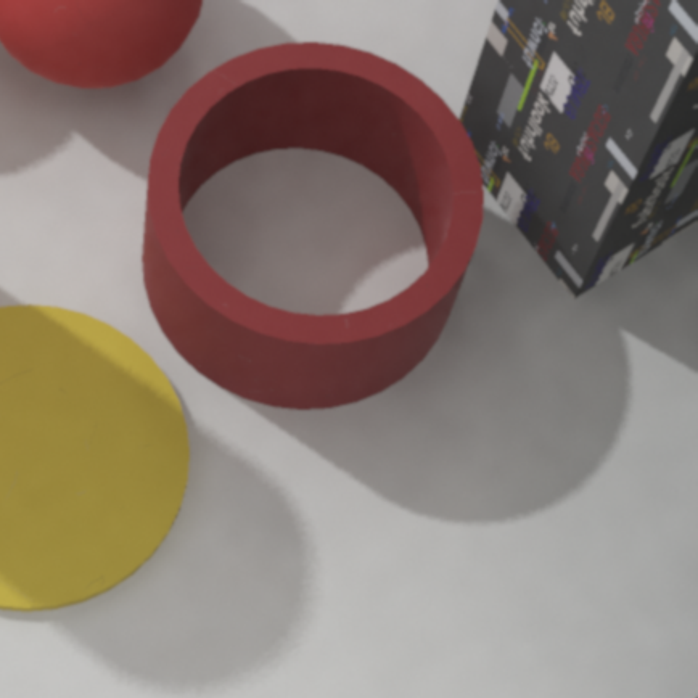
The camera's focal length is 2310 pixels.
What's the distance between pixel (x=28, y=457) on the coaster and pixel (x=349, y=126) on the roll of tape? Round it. approx 14 centimeters
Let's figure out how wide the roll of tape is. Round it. Around 9 centimeters, I'd say.
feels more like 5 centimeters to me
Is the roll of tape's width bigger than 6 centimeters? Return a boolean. True
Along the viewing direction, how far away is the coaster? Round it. About 65 centimeters from the camera.
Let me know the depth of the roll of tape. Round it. The roll of tape sits about 68 centimeters away.
